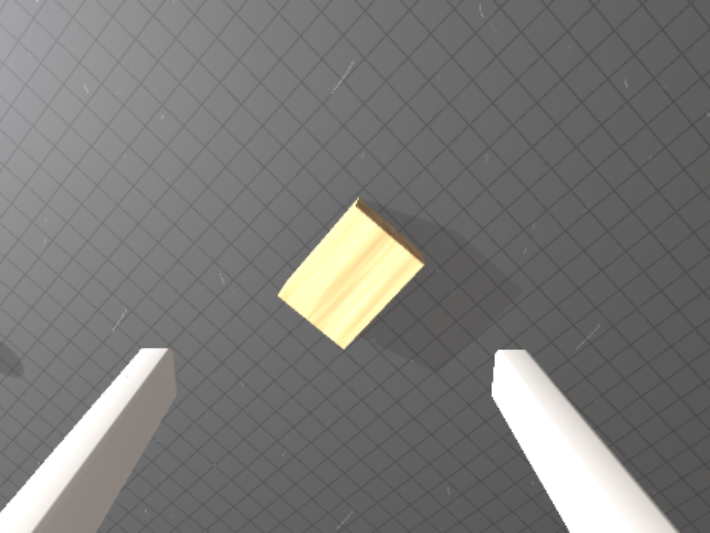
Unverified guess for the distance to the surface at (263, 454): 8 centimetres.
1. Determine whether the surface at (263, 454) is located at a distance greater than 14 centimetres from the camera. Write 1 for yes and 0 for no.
1
